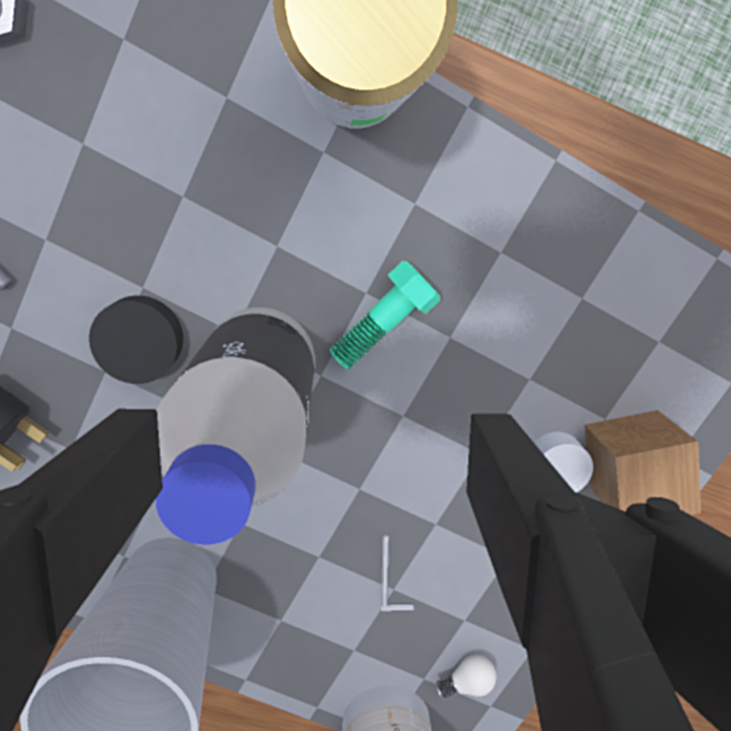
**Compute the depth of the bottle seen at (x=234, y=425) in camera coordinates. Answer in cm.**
21.9 cm

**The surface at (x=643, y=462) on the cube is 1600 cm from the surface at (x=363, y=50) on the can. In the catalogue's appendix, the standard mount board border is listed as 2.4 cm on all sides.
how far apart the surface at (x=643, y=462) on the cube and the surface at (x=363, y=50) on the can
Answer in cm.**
That 1600 cm doesn't fit this picture. I'd estimate 25 cm.

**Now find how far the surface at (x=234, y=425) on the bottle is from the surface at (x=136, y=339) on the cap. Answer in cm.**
13.2 cm

